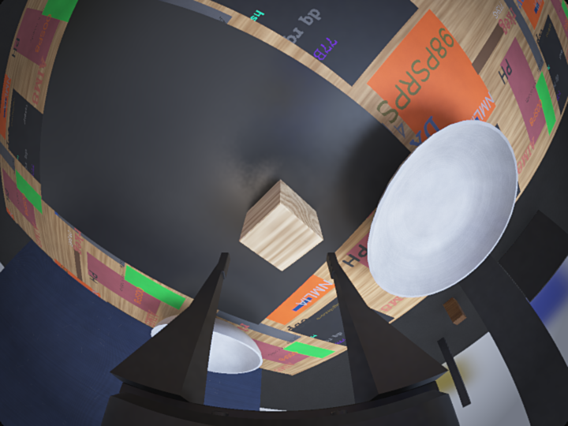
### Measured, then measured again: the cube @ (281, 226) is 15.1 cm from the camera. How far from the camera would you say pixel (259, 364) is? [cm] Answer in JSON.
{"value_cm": 27.4}

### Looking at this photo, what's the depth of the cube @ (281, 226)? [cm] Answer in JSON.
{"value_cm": 15.1}

